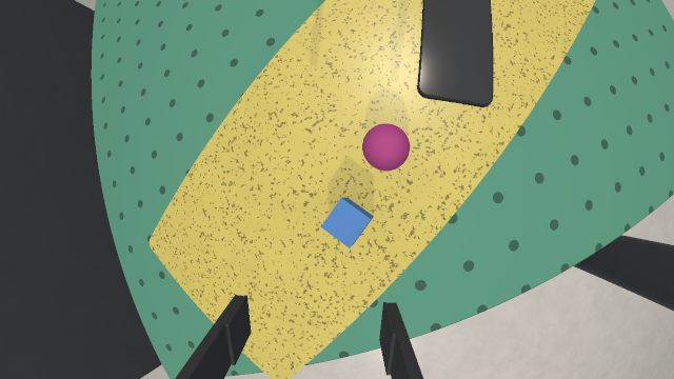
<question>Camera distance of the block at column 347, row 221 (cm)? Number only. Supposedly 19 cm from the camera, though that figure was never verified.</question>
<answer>23.9</answer>
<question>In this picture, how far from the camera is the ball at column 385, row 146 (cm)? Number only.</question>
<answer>22.4</answer>
